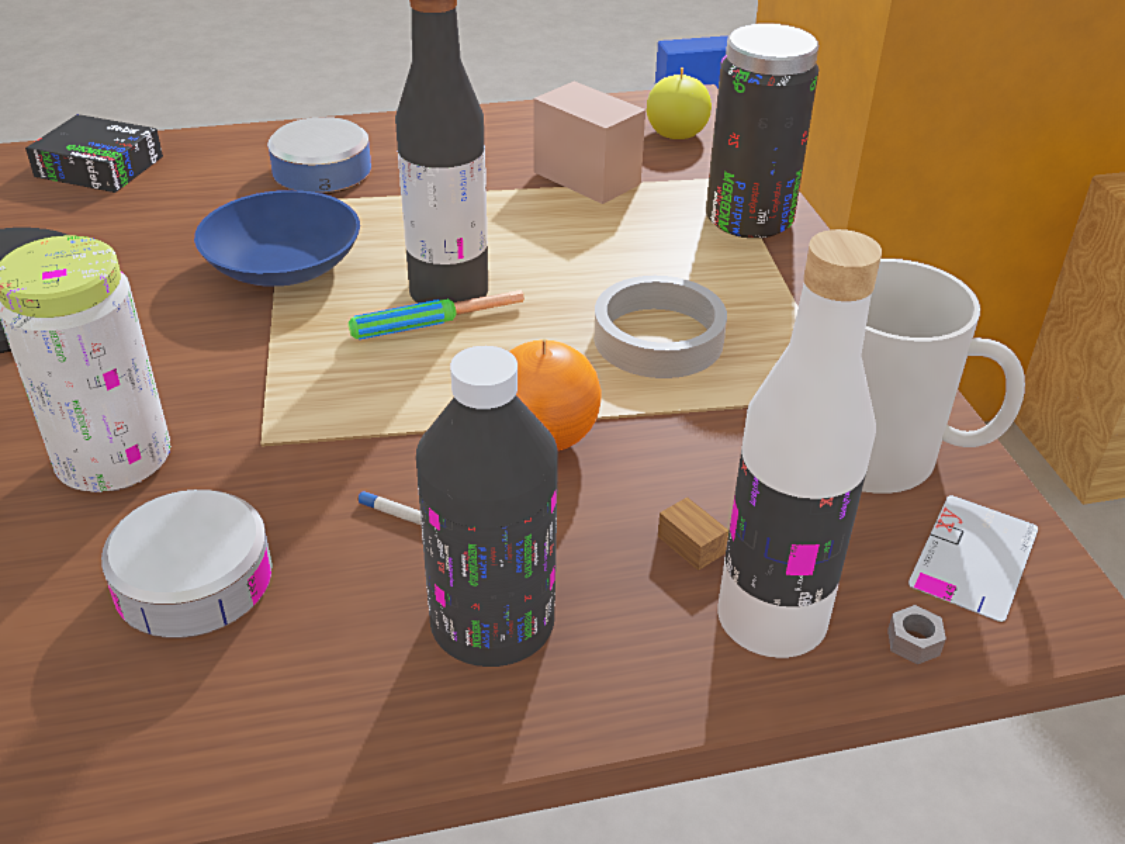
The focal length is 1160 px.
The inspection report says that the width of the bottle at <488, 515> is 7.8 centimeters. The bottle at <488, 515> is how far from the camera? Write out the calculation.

Real span ≈ 7.8 cm (from the question)
Edge pixels: (419, 506), (556, 506)
Span in pixels = 556 - 419 = 137 px
Distance = focal length * real span / span in pixels = 1160 * 7.8 / 137 = 66.0 cm
